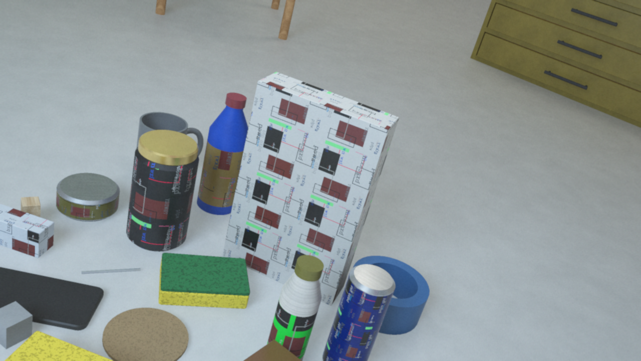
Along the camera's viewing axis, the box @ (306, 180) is 29.9 inches out.
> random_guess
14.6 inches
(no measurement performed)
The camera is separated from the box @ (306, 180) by 29.9 inches.
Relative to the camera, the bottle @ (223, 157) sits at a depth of 35.3 inches.
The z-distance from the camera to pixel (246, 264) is 33.2 inches.
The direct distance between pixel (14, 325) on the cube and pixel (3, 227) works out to 6.9 inches.
